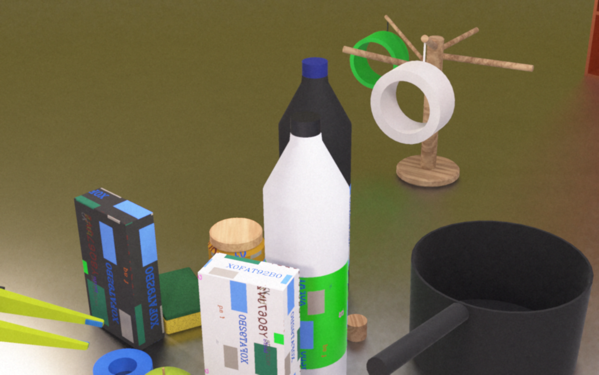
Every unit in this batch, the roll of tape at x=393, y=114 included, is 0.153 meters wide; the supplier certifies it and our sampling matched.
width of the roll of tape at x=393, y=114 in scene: 0.153 meters
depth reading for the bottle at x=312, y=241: 1.121 meters
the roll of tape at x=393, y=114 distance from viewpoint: 1.615 meters
